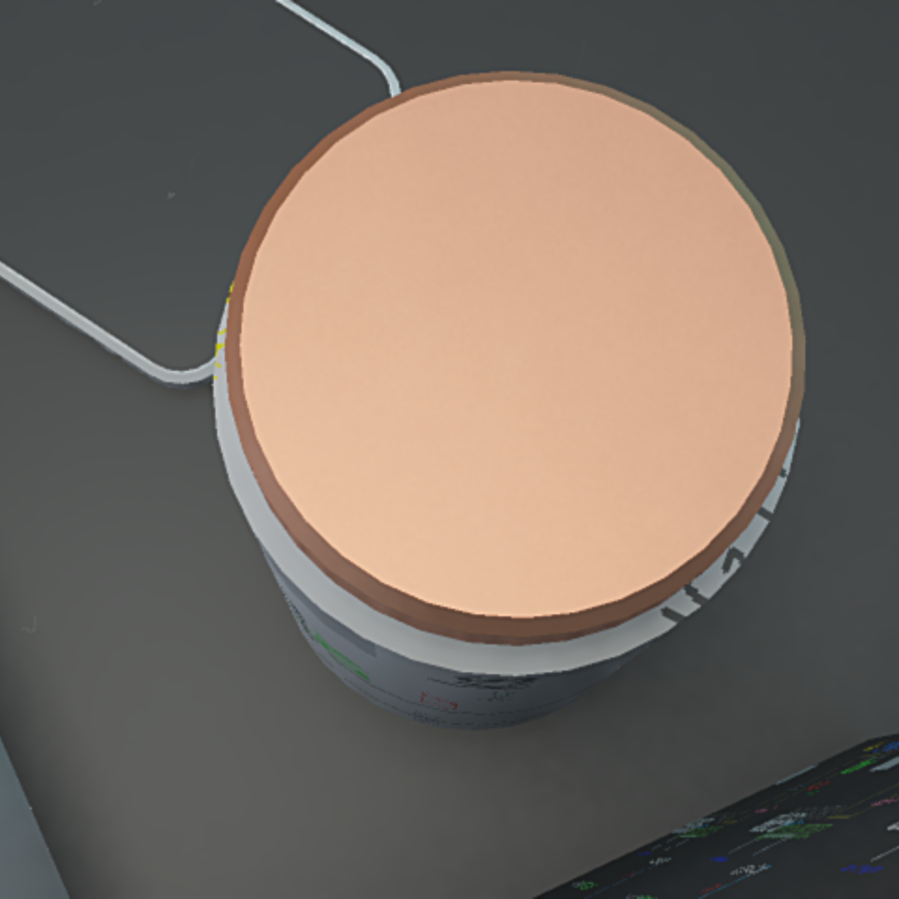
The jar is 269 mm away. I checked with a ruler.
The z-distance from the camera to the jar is 269 mm.
